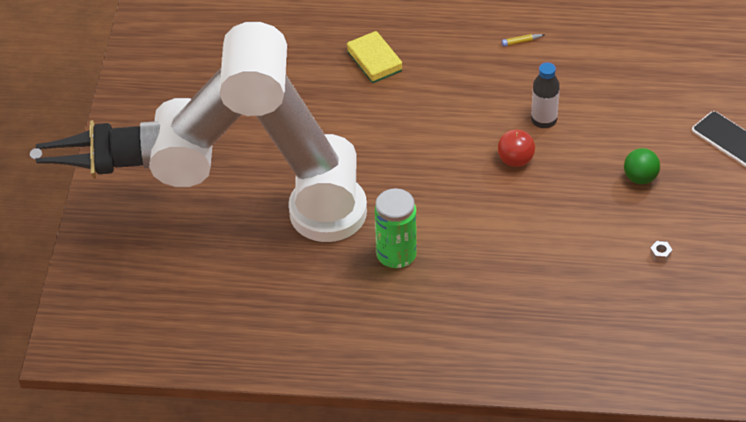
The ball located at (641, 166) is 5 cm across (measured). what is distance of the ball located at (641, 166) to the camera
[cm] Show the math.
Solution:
Physical size ≈ 5.0 cm (given)
Endpoints: (626, 158), (657, 173)
Apparent size = √((657 − 626)² + (173 − 158)²) = 34 px
Focal length ≈ 1820 px
Depth = focal length × physical size ÷ apparent size = 1820 × 5.0 ÷ 34 = 267.6 cm
